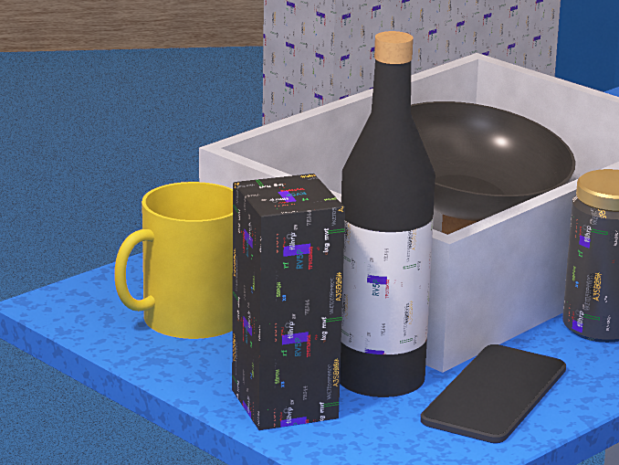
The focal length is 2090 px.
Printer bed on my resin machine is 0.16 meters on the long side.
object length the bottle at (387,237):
0.31 meters
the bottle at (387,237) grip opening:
0.07 meters
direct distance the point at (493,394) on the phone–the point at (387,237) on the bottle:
0.17 meters
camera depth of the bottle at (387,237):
1.68 meters
